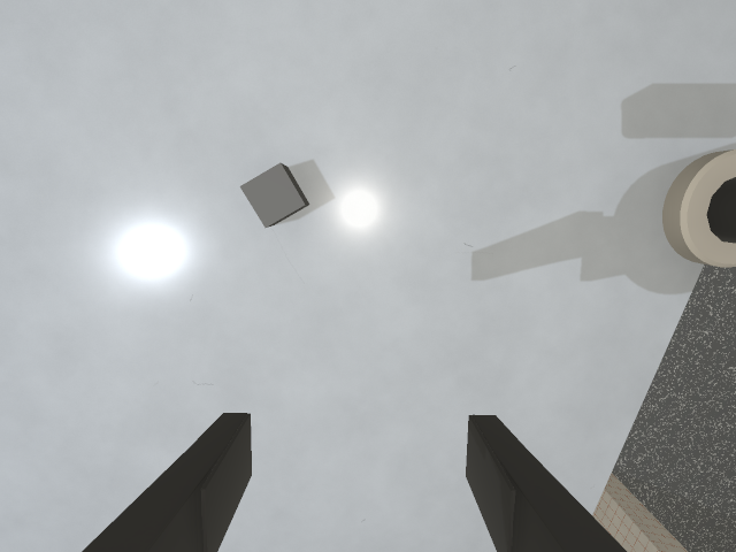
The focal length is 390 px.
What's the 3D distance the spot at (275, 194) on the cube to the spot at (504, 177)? 17 centimetres
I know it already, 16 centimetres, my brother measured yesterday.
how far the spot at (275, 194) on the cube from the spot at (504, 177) 16 centimetres
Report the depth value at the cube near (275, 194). 24 centimetres
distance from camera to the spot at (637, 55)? 26 centimetres
